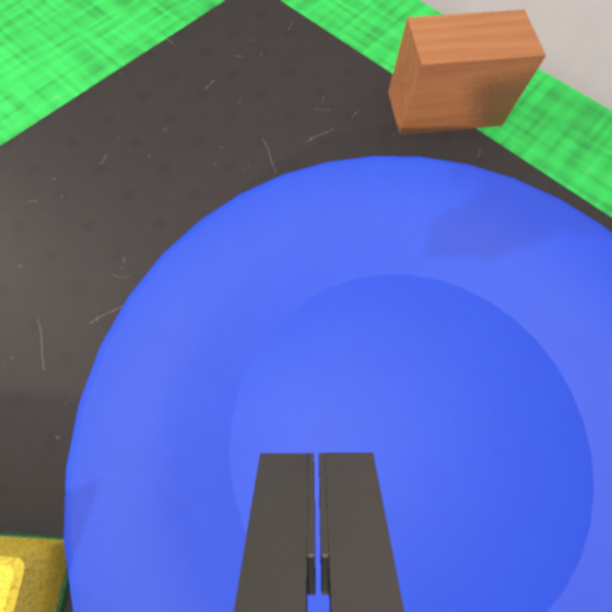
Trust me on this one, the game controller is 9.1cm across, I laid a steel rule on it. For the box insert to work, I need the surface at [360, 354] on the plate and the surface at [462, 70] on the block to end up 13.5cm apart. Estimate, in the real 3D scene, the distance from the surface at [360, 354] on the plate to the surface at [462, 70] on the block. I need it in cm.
15

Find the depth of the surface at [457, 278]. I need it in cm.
19.5

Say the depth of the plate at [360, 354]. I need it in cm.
18.2

